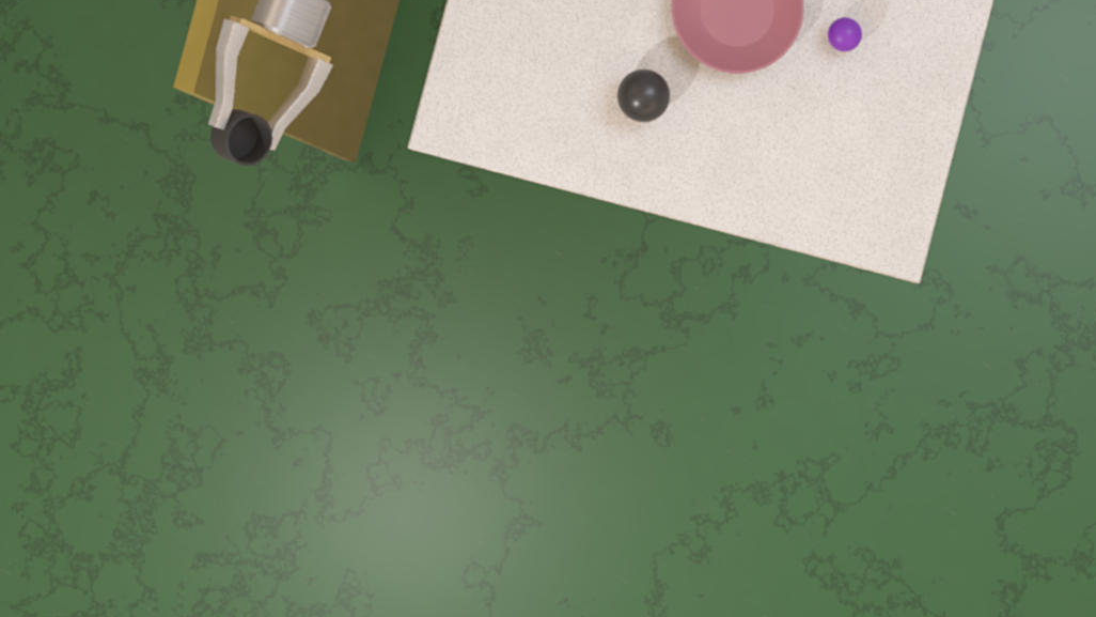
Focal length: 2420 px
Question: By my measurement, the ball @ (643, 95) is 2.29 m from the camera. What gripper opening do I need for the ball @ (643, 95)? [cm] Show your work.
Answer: Depth = 229.0 cm, as given
Edge pixels: (624, 76), (661, 114)
Apparent size = √((661 - 624)² + (114 - 76)²) = 53 px
Real size = depth × apparent size / focal length = 229.0 × 53 / 2420 = 5.0 cm
